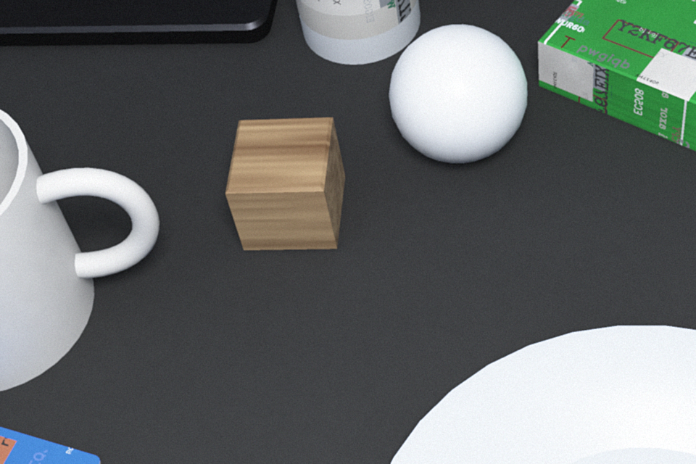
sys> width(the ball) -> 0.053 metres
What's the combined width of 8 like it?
0.424 metres.

